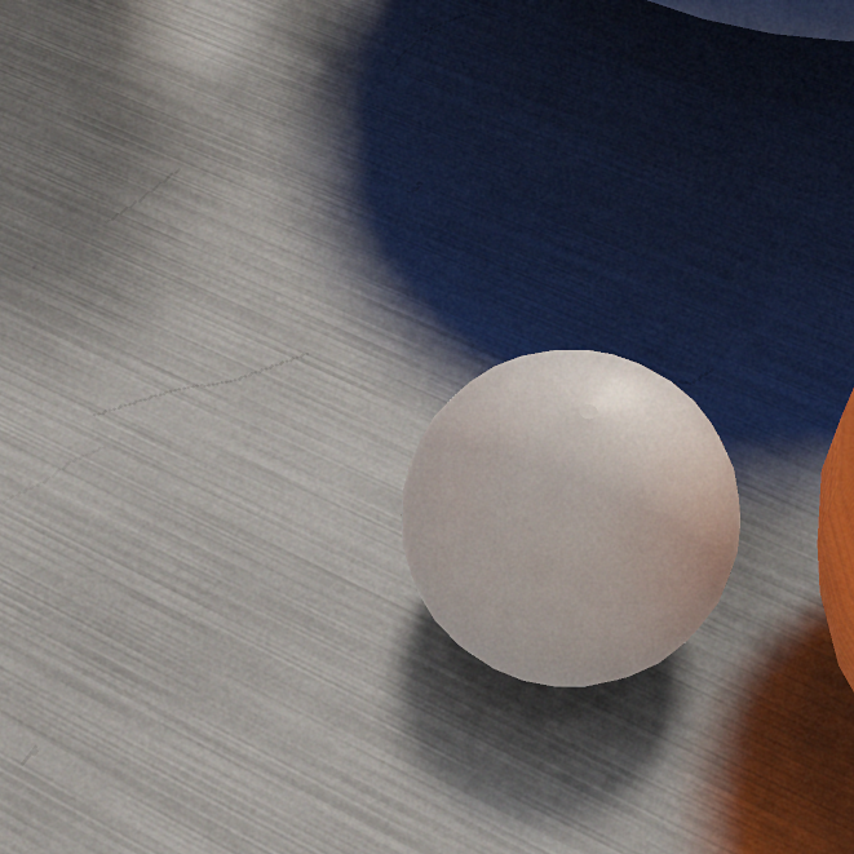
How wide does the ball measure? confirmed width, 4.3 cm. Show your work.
Real size = 4.3 cm (as stated)
There's nothing to calculate: the width is 4.3 cm.
